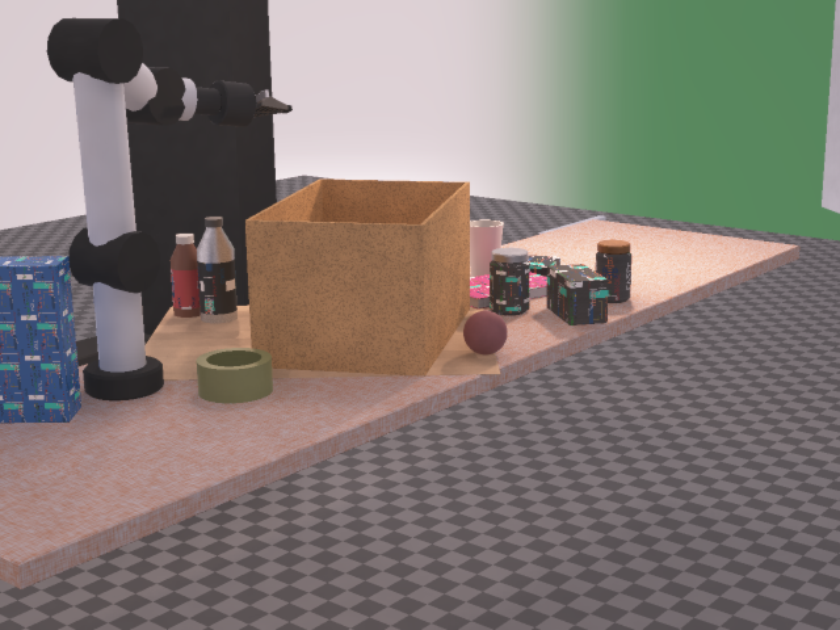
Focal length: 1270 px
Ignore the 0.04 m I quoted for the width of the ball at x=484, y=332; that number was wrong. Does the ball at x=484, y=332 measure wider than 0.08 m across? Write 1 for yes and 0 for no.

0

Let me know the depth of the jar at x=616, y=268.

Estimated at 2.19 m.

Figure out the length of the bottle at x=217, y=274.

I'd say 0.17 m.

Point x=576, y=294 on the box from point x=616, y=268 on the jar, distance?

Approximately 0.16 m.

